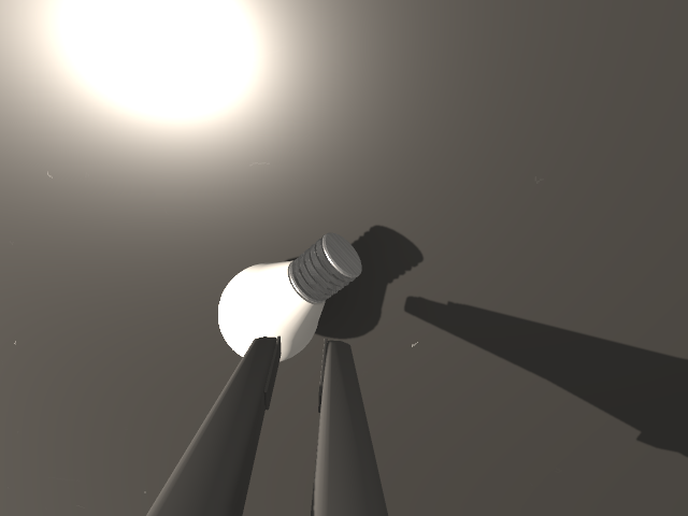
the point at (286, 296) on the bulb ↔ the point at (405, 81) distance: 7.2 cm
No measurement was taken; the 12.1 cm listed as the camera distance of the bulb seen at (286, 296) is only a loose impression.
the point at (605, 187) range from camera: 10.7 cm
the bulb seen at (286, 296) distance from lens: 11.9 cm
